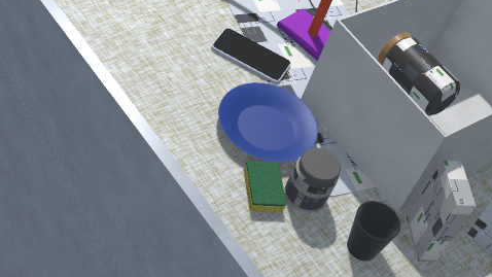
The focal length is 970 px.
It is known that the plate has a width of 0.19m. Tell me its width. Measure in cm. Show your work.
Real size = 19.0 cm (as stated)
There's nothing to calculate: the width is 19.0 cm.
